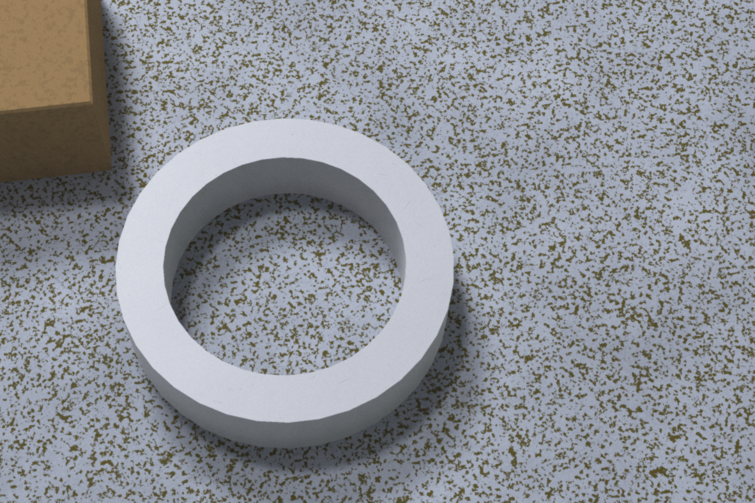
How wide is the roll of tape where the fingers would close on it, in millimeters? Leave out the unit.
105
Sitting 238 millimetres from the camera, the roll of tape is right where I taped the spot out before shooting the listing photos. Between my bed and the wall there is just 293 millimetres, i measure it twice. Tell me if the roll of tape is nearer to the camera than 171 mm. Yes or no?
No
